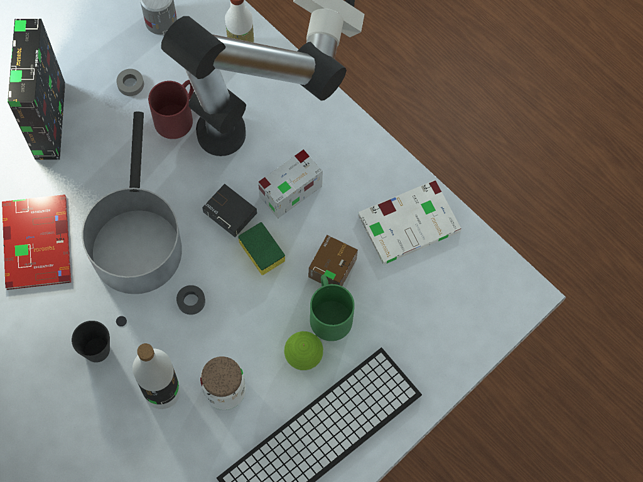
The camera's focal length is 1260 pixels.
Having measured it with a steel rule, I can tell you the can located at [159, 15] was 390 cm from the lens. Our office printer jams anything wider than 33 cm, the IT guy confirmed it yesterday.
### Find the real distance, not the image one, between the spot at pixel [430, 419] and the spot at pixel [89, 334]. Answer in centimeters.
100

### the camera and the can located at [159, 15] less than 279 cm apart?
No.

